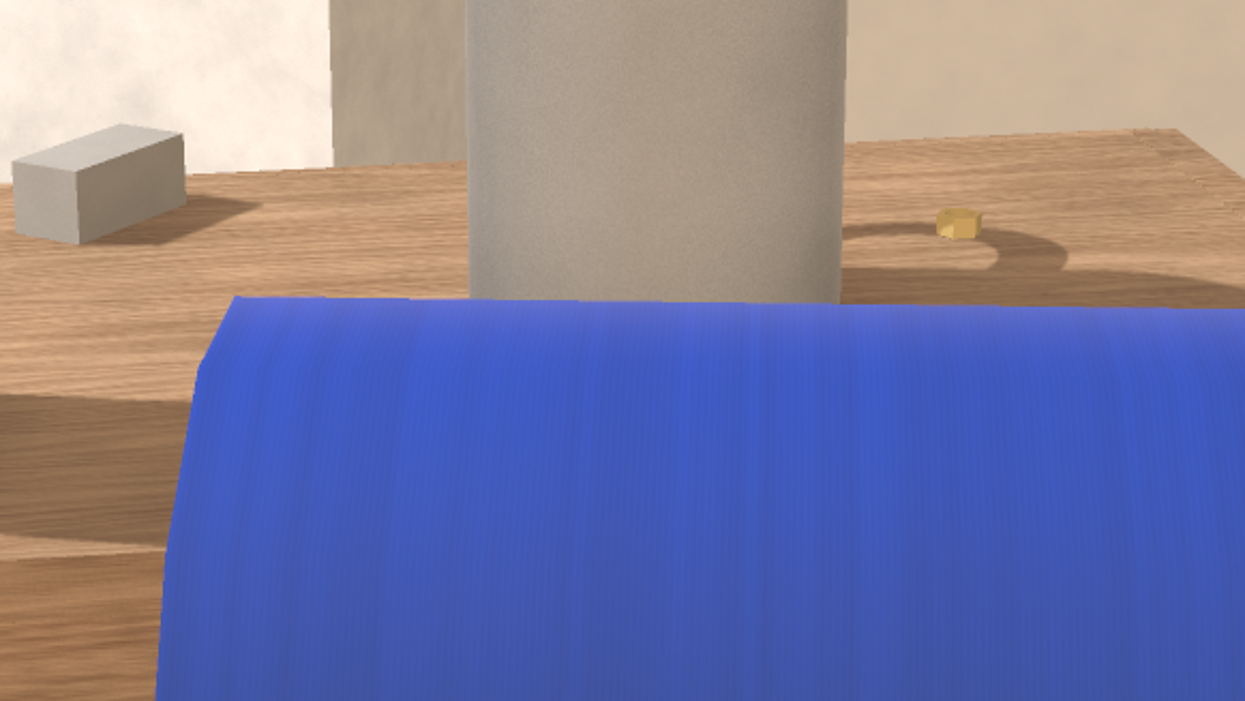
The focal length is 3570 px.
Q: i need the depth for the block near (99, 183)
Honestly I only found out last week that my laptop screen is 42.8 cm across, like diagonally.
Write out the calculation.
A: Real size: about 2.5 cm
Edges: (84, 136), (115, 229)
Apparent size = sqrt((115 - 84)^2 + (229 - 136)^2) = 98 px
Distance from the camera = focal length * real size / apparent size = 3570 * 2.5 / 98 = 91.1 cm
